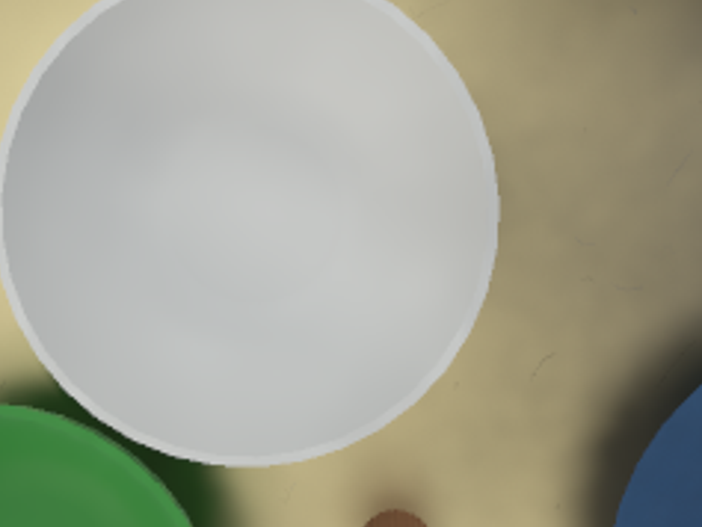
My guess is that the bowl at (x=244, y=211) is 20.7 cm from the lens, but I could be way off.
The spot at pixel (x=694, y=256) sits 26.5 cm from the camera.
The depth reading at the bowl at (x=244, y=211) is 25.7 cm.
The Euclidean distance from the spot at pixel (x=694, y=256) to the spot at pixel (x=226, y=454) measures 16 cm.
